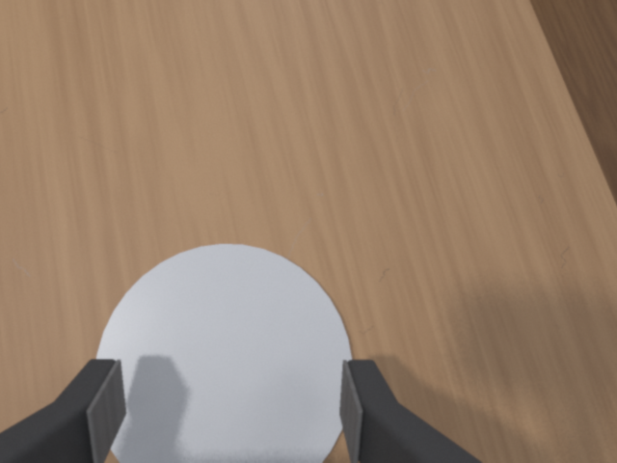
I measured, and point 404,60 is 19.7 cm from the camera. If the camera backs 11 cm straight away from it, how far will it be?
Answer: That would be 30.7 cm.
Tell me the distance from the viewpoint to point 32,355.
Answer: The depth is 14.5 cm.
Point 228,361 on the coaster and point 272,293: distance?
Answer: I get 2.9 cm.
